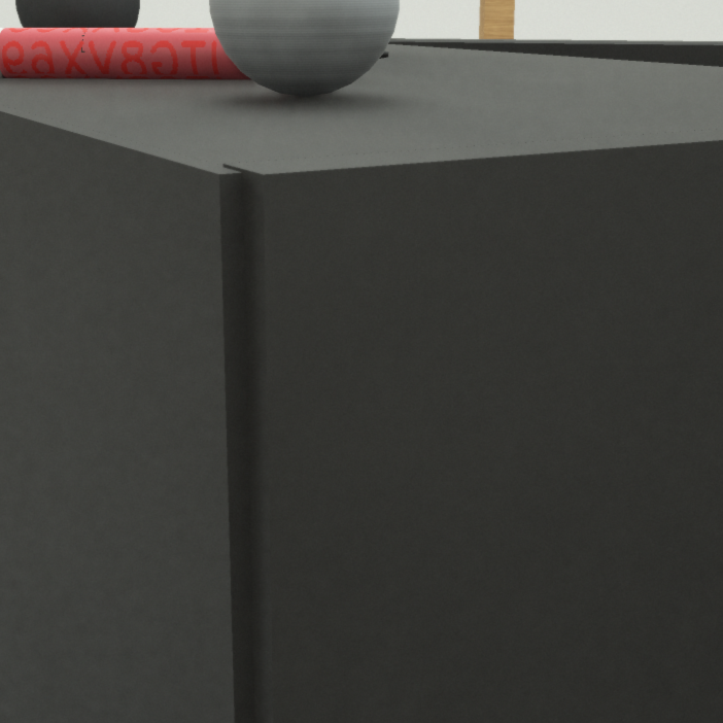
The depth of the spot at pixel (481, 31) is 2.68 meters.
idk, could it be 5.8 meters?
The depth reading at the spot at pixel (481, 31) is 2.68 meters.
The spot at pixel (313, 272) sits 0.19 meters from the camera.
